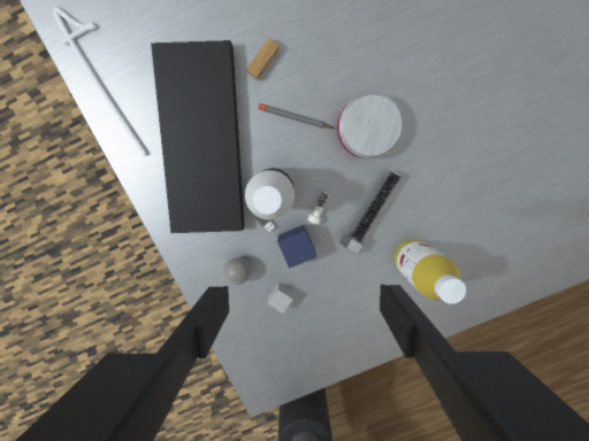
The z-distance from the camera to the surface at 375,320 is 54.1 centimeters.
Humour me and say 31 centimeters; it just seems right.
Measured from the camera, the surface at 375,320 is 54.1 centimeters away.
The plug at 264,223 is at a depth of 50.2 centimeters.
